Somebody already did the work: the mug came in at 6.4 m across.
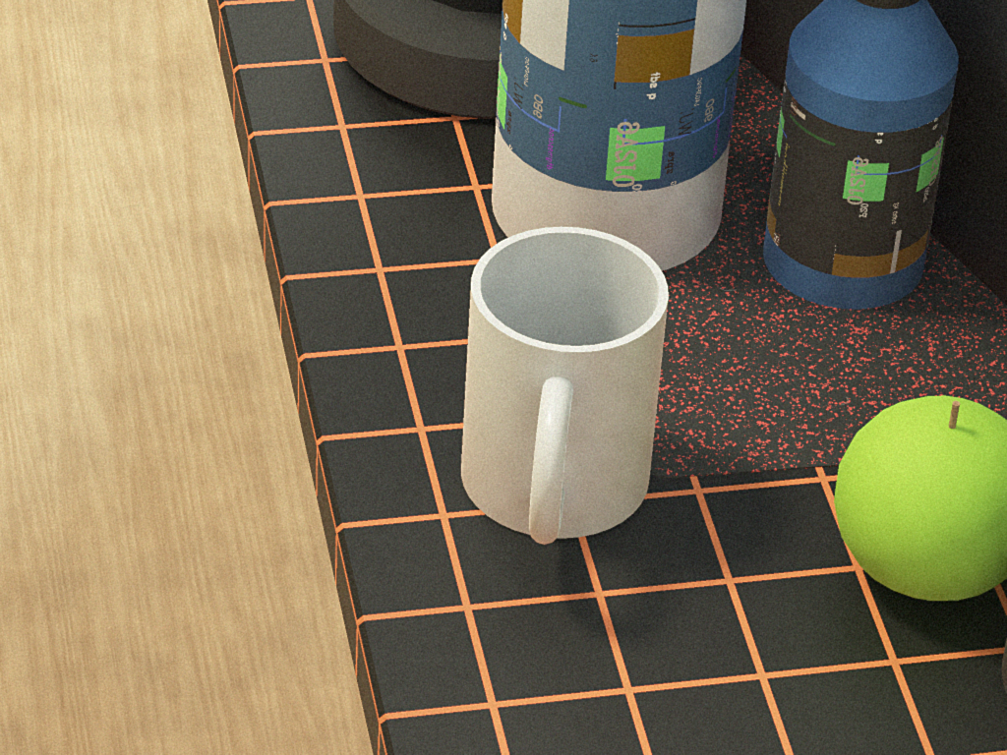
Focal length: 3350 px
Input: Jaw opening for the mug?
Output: I think there's been a mix-up: it looks like 6.4 cm, not 6.4 m.
